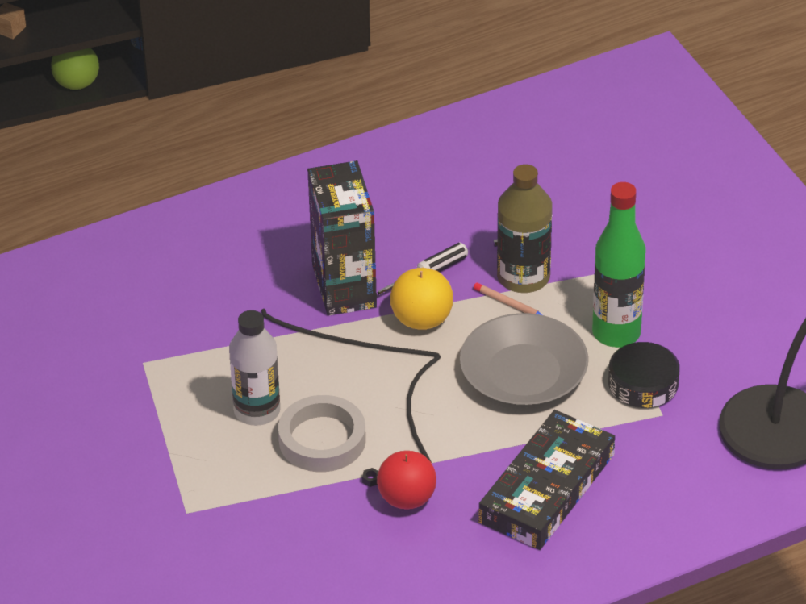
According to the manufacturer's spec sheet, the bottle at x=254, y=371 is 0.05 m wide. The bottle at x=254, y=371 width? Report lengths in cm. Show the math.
Real size = 5.0 cm, as given
There's nothing to calculate: the width is 5.0 cm.
